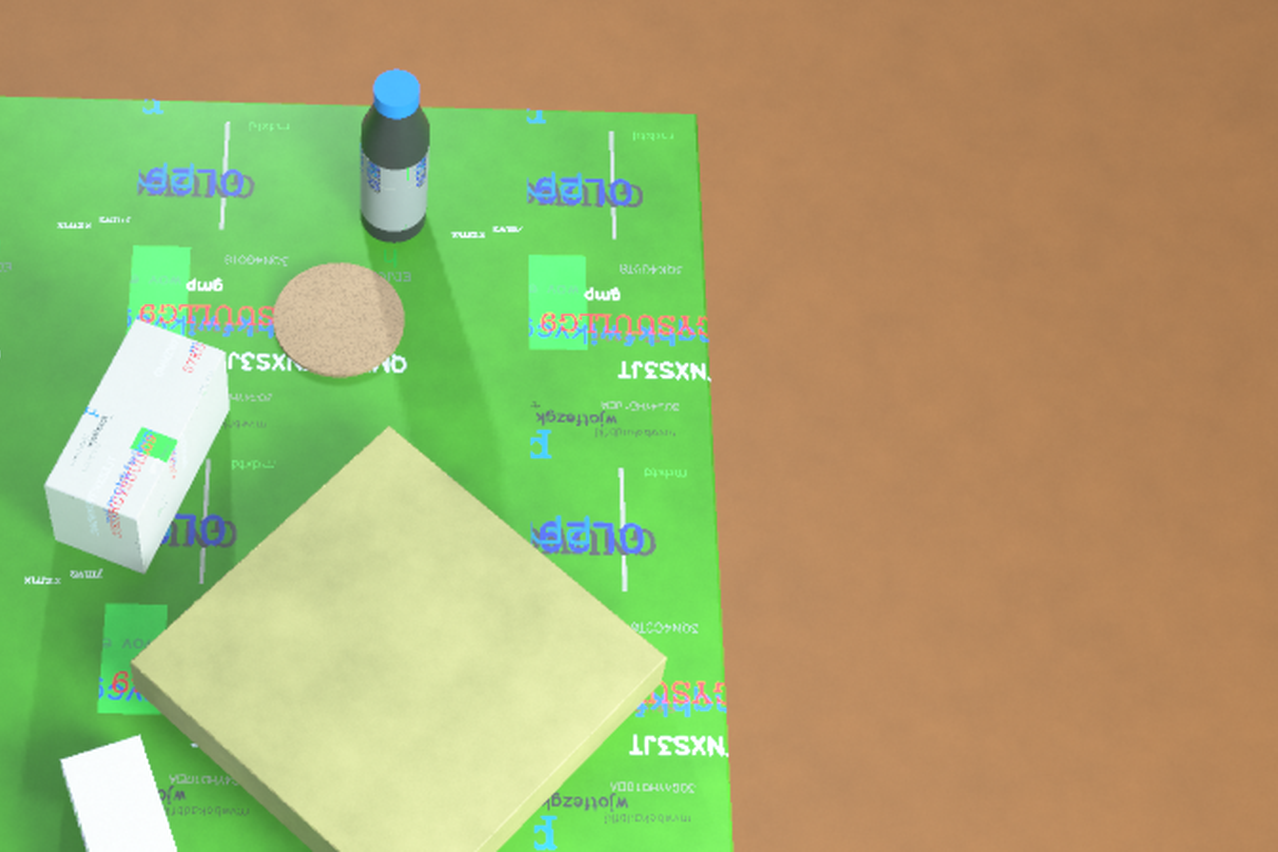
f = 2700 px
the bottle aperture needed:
4 centimetres.
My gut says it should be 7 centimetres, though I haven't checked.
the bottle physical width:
4 centimetres.
